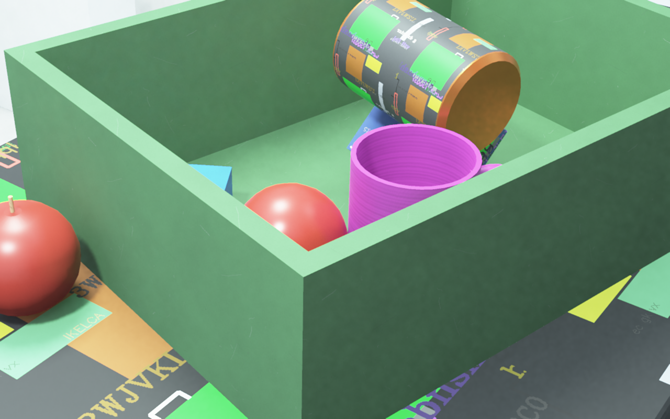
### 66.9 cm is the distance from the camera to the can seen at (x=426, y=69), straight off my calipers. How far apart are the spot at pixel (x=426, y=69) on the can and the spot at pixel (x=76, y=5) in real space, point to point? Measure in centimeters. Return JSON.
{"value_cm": 133.4}

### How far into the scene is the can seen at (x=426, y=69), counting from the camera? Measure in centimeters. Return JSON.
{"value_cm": 66.9}

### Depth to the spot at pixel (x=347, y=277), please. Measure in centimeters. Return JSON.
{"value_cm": 50.5}

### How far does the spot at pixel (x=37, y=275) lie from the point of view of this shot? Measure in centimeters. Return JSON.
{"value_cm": 61.1}

